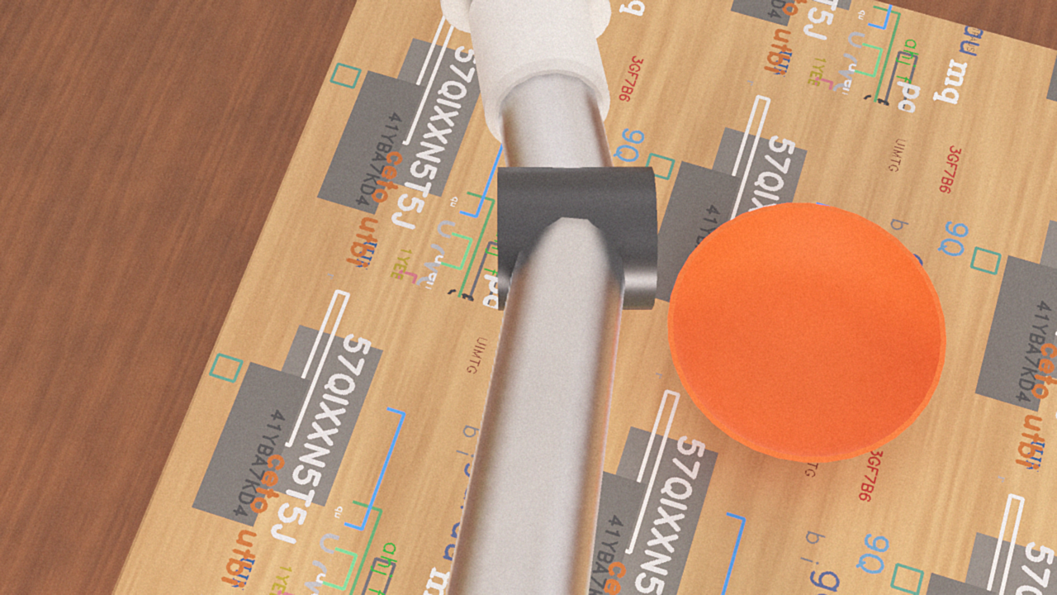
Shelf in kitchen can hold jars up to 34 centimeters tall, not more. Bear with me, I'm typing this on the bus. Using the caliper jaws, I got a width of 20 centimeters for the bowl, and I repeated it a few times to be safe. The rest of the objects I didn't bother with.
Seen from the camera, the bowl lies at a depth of 138 centimeters.
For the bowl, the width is 20 centimeters.
